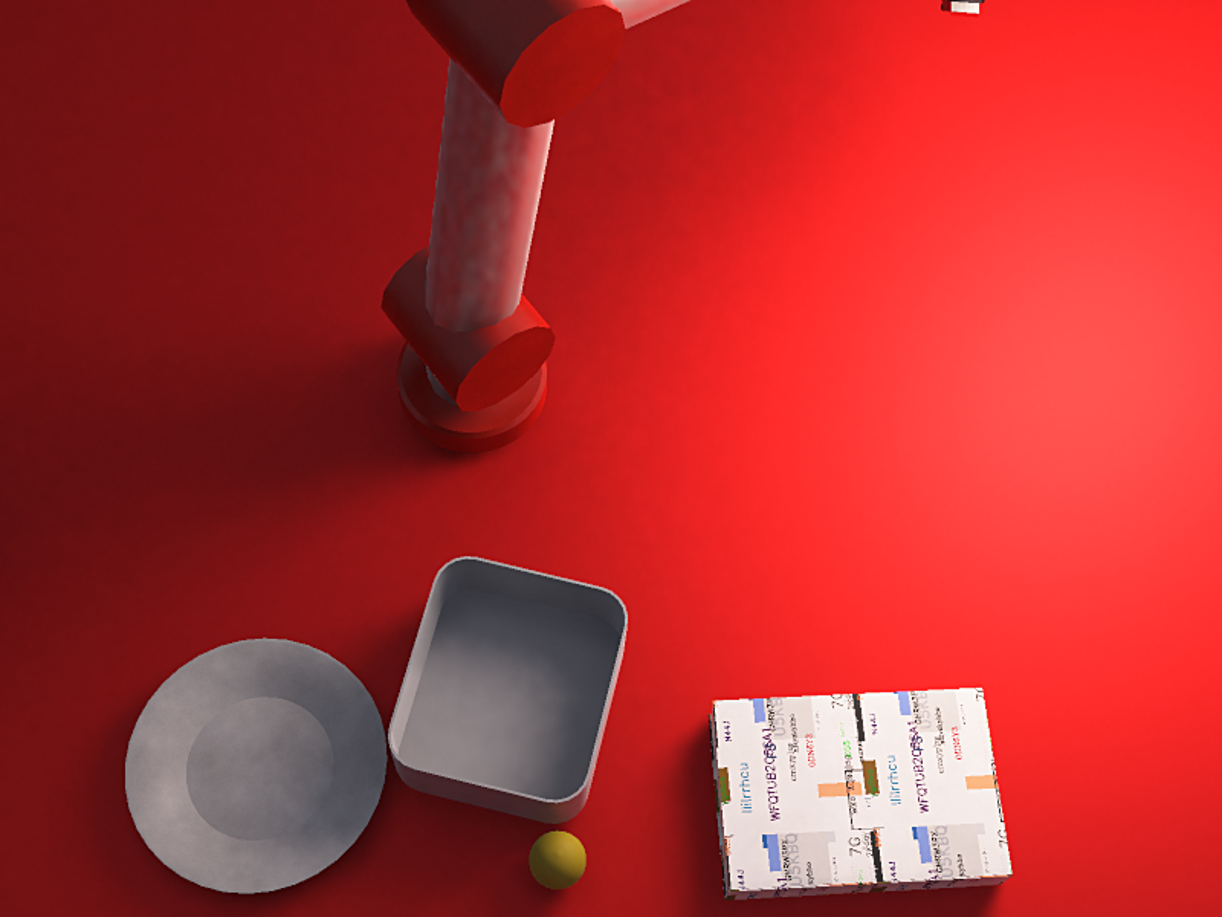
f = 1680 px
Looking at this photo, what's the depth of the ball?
Roughly 1.24 meters.
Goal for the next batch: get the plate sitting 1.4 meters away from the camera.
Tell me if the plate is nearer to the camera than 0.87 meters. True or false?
False
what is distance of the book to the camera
Somewhere near 1.27 meters.
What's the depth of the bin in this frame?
Somewhere near 1.33 meters.
